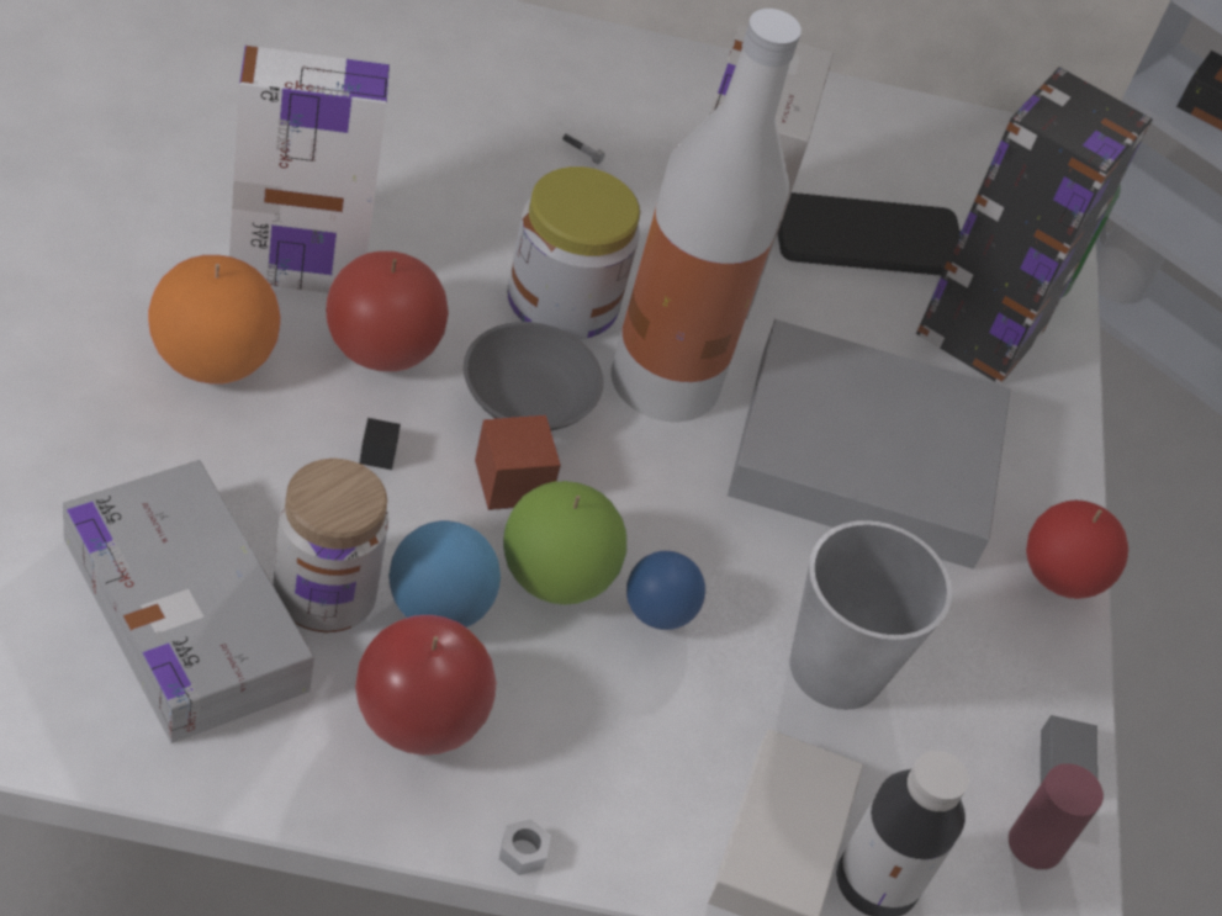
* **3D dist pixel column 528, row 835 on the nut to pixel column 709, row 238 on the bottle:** 37.6 cm.
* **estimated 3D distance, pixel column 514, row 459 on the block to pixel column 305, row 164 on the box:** 23.1 cm.
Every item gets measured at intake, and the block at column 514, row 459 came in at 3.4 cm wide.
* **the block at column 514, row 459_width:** 3.4 cm.
